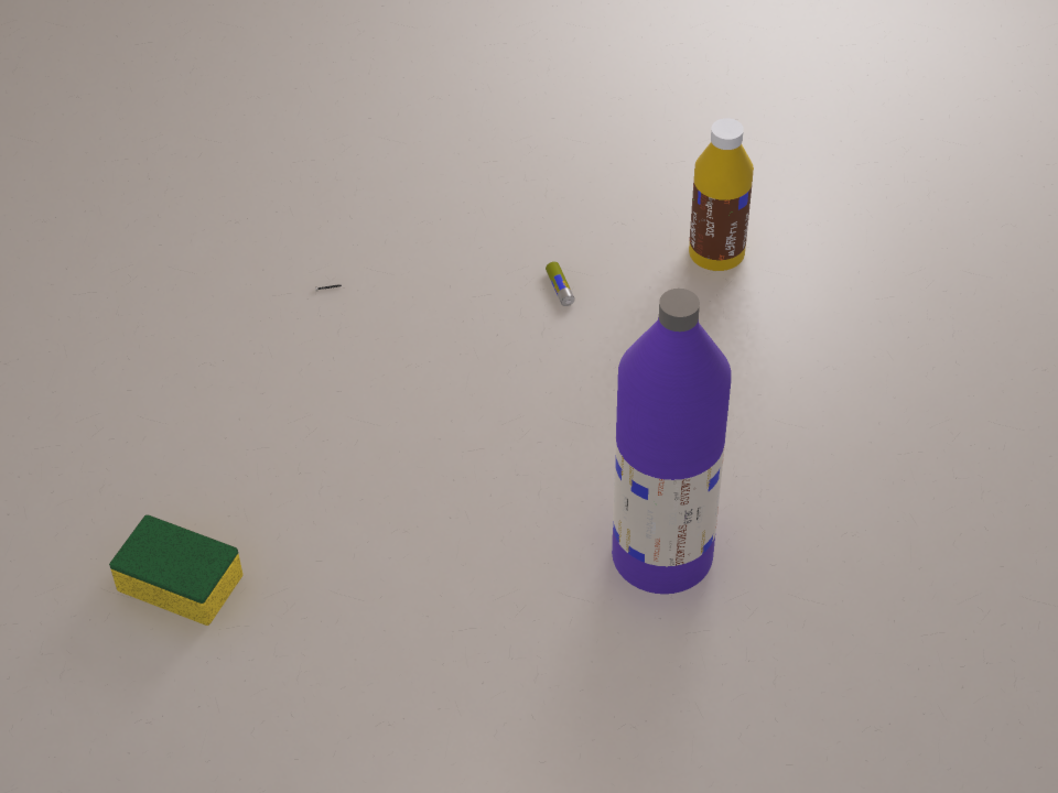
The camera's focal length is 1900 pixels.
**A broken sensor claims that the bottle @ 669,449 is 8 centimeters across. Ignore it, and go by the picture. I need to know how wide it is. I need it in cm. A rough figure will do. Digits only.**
9

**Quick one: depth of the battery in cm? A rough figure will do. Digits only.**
185

